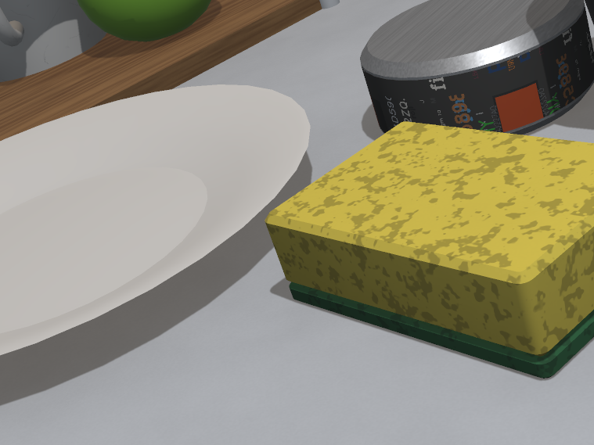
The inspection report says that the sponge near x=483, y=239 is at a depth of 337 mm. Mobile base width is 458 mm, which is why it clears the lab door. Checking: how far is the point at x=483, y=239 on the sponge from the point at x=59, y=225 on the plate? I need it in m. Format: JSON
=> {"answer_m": 0.273}
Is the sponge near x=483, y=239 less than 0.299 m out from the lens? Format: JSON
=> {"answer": false}
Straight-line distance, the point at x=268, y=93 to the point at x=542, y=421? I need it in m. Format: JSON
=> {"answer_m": 0.291}
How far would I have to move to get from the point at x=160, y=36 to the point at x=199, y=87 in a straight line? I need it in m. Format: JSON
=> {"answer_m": 0.157}
